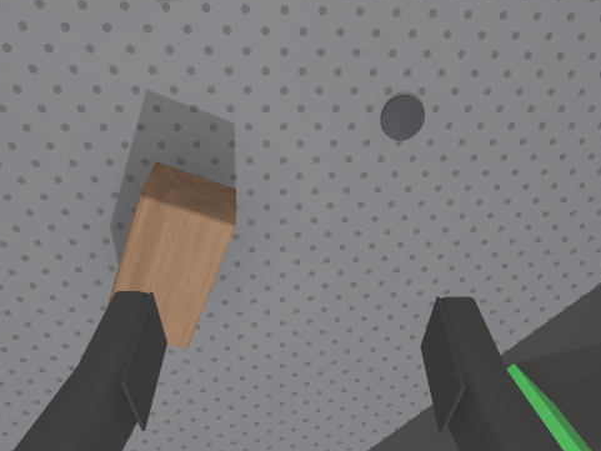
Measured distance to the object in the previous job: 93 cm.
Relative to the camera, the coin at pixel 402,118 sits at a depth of 22.1 cm.
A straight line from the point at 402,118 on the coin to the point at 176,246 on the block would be 11.8 cm long.
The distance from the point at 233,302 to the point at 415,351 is 11.7 cm.
